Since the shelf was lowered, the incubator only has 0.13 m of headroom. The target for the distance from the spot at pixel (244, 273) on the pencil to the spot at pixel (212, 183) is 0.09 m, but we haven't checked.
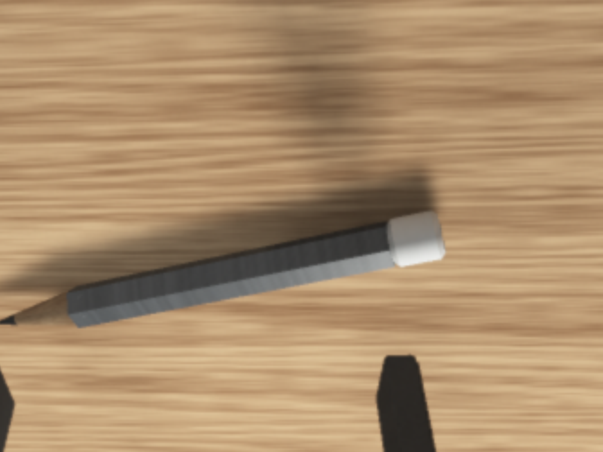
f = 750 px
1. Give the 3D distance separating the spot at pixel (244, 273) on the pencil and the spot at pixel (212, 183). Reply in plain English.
Looks like 0.02 m.
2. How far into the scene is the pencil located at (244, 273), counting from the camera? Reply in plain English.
Approximately 0.15 m.
